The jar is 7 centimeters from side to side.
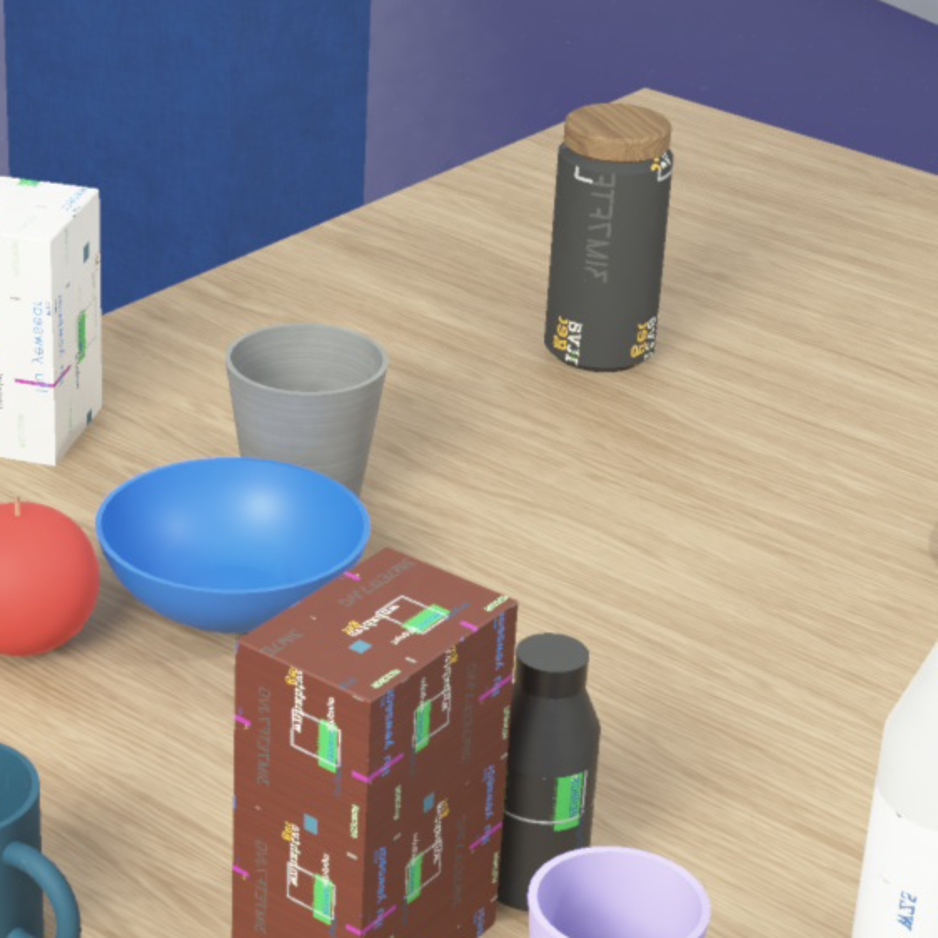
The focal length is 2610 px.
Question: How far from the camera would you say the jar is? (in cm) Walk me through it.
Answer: Actual size = 7.0 cm (your figure)
Endpoints: (553, 233), (664, 242)
Size in pixels = sqrt((664 - 553)^2 + (242 - 233)^2) = 111 px
Depth = focal length * actual size / size in pixels = 2610 * 7.0 / 111 = 164.6 cm
